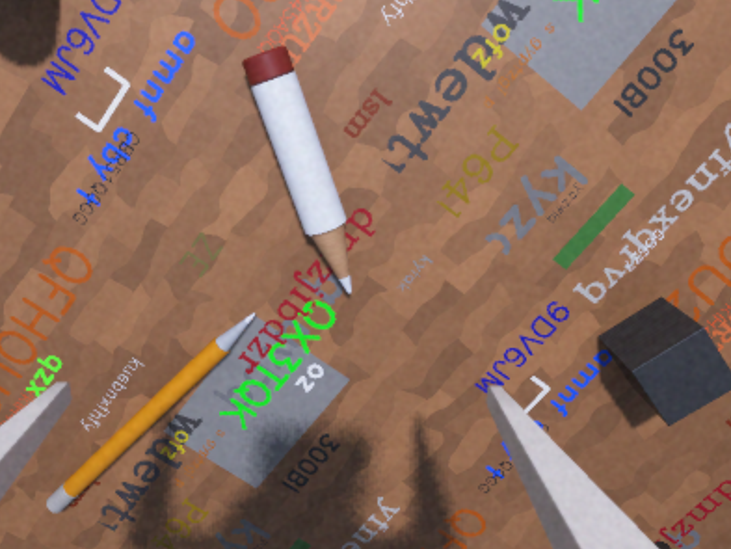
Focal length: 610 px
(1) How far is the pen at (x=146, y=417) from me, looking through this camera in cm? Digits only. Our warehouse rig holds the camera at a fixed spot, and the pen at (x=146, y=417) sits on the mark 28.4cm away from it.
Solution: 28.4
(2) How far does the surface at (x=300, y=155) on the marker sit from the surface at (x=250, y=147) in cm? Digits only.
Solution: 2.9
